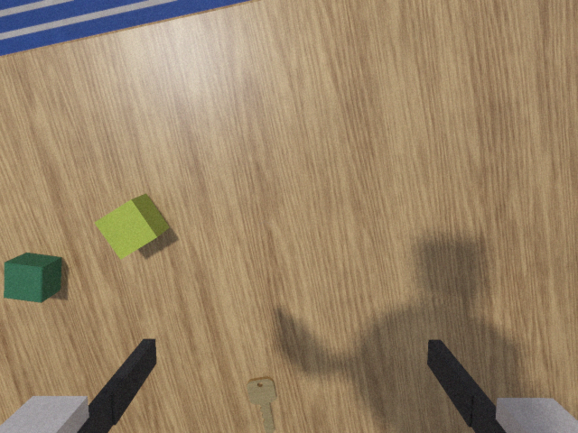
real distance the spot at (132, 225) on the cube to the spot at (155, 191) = 3.4cm
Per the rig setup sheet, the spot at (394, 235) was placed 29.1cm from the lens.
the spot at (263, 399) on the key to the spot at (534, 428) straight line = 25.1cm
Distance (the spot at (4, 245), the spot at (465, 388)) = 30.7cm
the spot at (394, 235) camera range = 29.1cm
